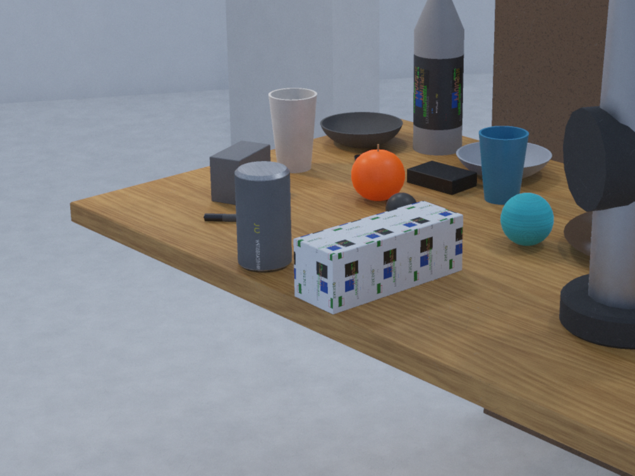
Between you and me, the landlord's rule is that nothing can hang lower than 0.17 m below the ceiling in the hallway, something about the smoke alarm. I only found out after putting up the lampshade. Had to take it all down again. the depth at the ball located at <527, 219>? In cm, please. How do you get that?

True size ≈ 6.5 cm
Opposite edges: (500, 219), (553, 219)
Size in the image = 553 − 500 = 53 px
Focal length ≈ 1380 px
Distance from the camera = focal length × true size / size in the image = 1380 × 6.5 / 53 = 169.2 cm
